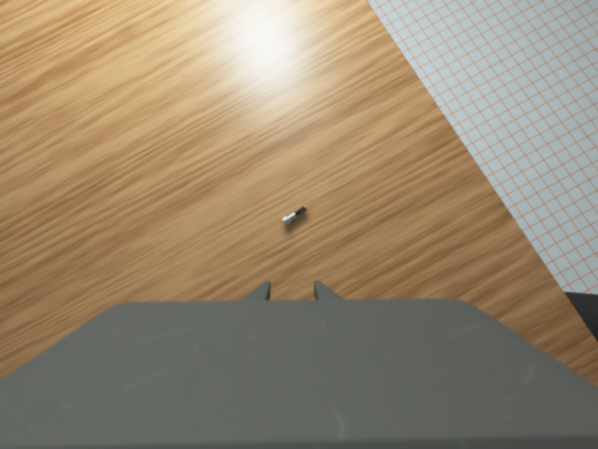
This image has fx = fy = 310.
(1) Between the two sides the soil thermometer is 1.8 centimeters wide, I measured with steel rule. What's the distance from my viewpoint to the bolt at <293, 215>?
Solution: Close to 41 centimeters.
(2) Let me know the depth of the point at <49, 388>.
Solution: About 4.5 centimeters.
